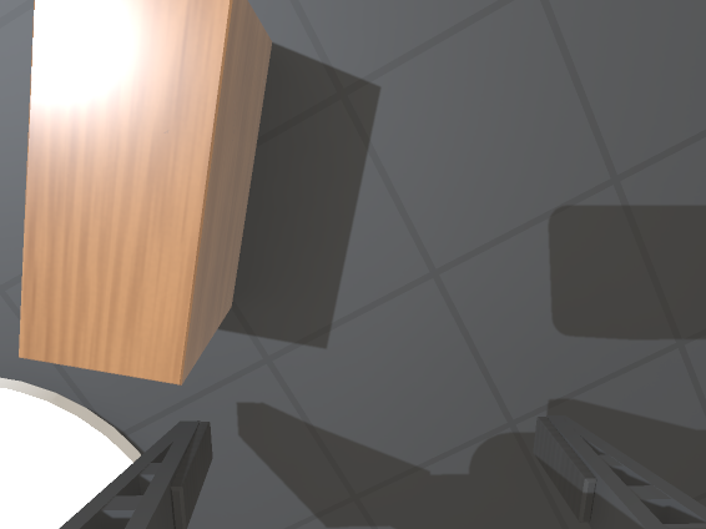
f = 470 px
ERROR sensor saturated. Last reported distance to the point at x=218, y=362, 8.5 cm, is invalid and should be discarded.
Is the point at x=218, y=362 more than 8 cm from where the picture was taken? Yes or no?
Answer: Yes
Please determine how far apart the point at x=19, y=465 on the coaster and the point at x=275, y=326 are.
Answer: 7.3 cm
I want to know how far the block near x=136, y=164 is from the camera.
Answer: 6.6 cm
